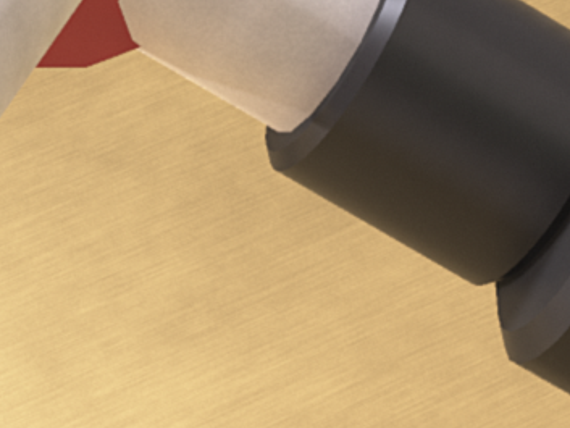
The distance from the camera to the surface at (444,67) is 86.8 cm.
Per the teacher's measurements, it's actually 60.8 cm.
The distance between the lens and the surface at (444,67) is 60.8 cm.
